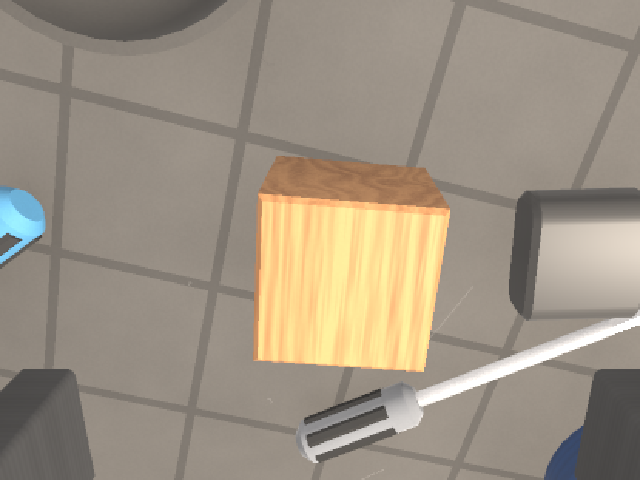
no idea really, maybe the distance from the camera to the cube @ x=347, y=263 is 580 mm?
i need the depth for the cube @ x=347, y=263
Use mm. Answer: roughly 125 mm
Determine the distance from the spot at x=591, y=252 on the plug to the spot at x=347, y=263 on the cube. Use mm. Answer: roughly 71 mm
